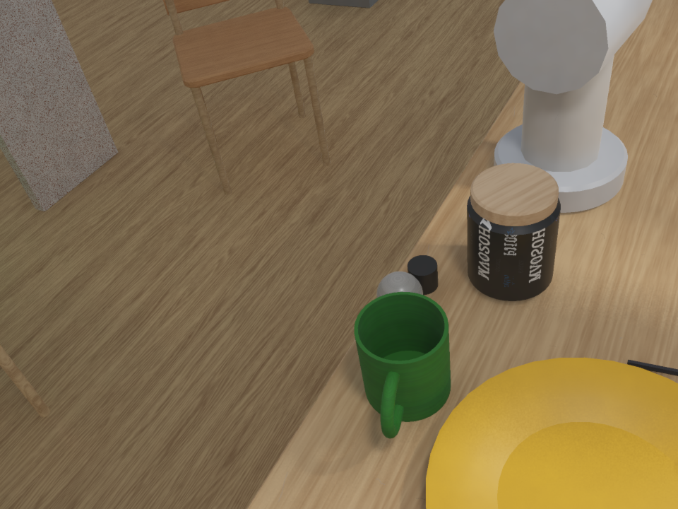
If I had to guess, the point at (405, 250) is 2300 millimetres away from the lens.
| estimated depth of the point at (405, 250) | 2023 millimetres. |
